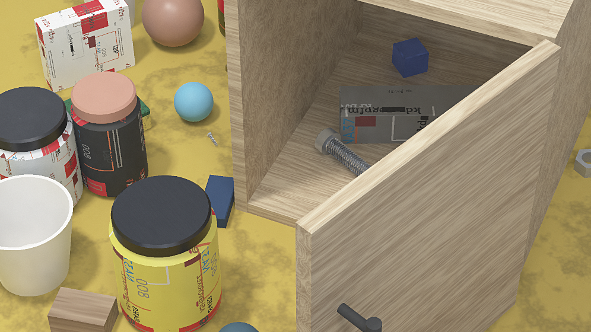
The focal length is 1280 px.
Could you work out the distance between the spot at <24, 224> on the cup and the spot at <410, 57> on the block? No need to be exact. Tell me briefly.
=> Just about 42 centimeters.
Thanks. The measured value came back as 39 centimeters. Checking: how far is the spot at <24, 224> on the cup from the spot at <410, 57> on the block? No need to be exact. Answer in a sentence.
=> The stated value is 39 centimeters.
